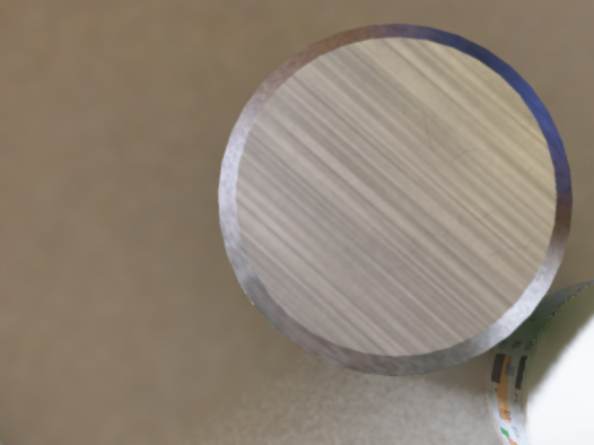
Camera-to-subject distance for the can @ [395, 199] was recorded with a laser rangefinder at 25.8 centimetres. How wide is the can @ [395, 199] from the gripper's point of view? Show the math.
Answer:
Depth = 25.8 cm (as stated)
Edges: (270, 75), (520, 325)
Size in the image = sqrt((520 - 270)**2 + (325 - 75)**2) = 354 px
Focal length ~ 1240 px
Actual size = depth * size in the image / focal length = 25.8 * 354 / 1240 = 7.4 cm
